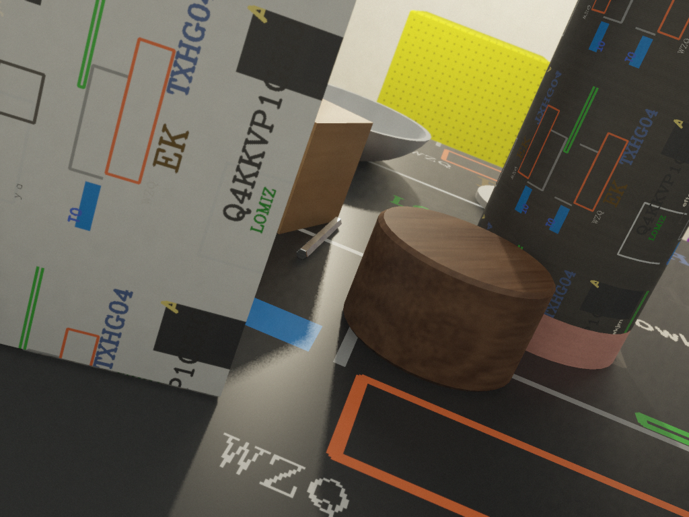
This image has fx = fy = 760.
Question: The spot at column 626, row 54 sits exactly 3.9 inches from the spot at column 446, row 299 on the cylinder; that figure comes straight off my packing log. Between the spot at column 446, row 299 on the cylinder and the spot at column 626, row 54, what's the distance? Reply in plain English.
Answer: You said it's 3.9 inches.

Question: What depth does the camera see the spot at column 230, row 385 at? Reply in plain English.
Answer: 7.2 inches from the camera.

